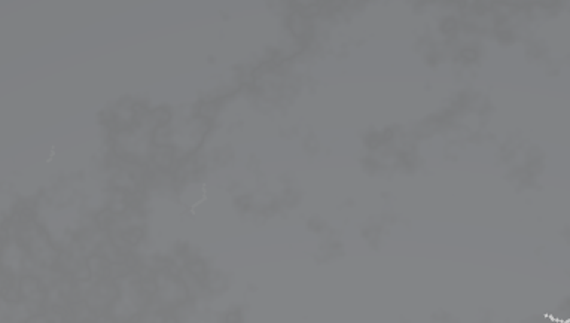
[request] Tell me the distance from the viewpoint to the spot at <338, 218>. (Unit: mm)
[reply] 280 mm
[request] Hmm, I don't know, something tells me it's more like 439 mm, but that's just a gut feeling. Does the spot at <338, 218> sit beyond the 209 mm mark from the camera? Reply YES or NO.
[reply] YES
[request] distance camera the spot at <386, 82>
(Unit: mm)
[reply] 282 mm
